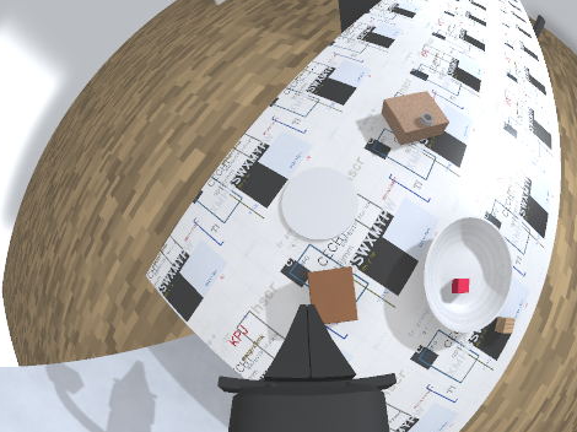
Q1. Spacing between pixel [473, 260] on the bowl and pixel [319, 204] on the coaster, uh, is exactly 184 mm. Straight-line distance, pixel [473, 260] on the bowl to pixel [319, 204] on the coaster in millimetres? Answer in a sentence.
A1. Measured point to point, pixel [473, 260] on the bowl and pixel [319, 204] on the coaster are 184 mm apart.

